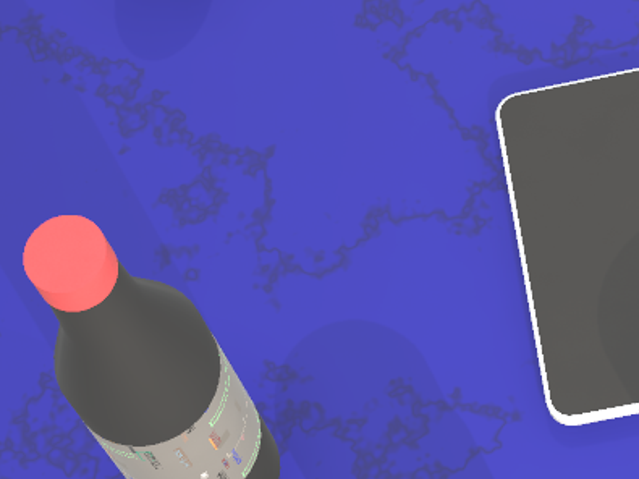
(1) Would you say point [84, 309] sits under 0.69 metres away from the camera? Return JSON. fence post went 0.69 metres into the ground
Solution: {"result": false}
